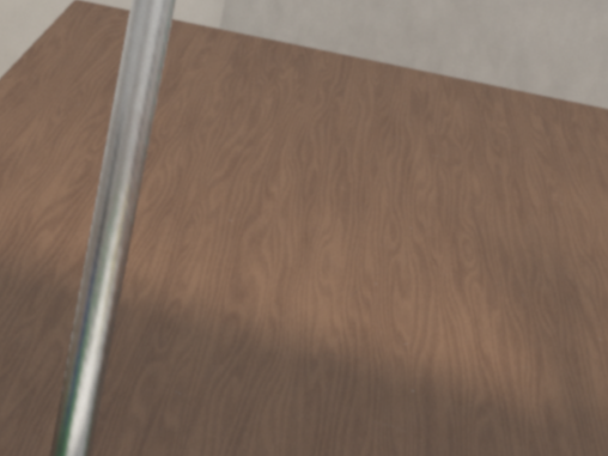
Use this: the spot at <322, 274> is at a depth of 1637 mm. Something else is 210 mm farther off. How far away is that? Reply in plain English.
That comes to 1847 mm.
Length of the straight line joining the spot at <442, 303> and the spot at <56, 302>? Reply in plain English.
In the real scene, the spot at <442, 303> and the spot at <56, 302> are separated by 301 mm, point to point.
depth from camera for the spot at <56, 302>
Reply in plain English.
The z-distance from the camera to the spot at <56, 302> is 1450 mm.
